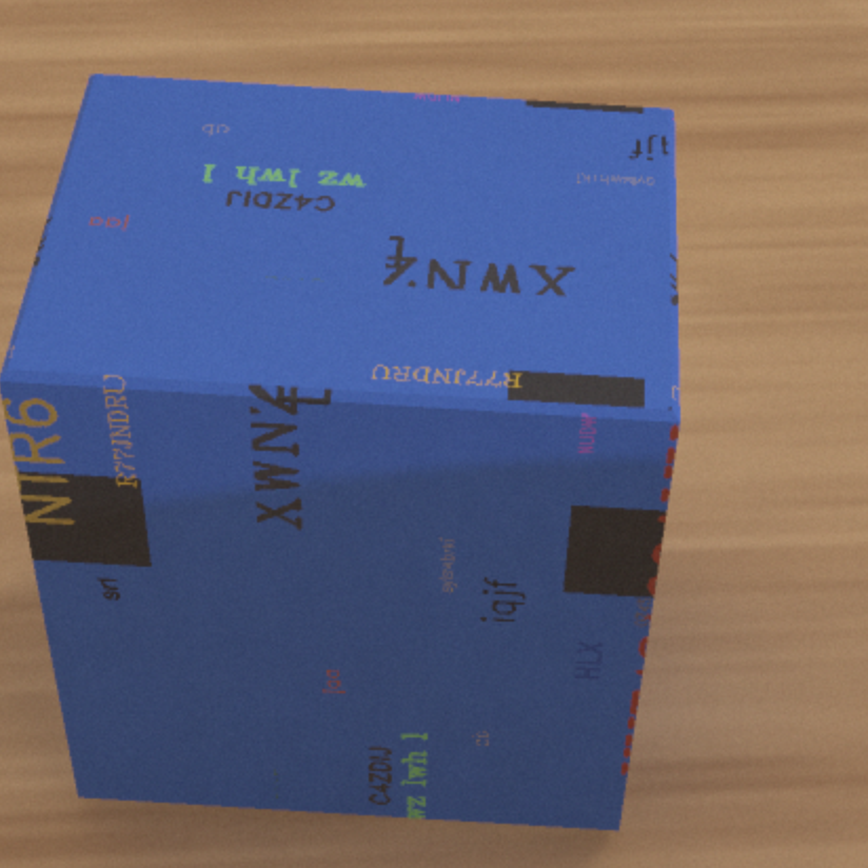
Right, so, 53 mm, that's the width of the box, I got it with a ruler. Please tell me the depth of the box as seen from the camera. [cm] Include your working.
Actual span = 5.3 cm (your figure)
Edge pixels: (8, 431), (670, 471)
Apparent span = sqrt((670 - 8)^2 + (471 - 431)^2) = 663 px
Focal length: about 2060 px
Distance = focal length * actual span / apparent span = 2060 * 5.3 / 663 = 16.5 cm
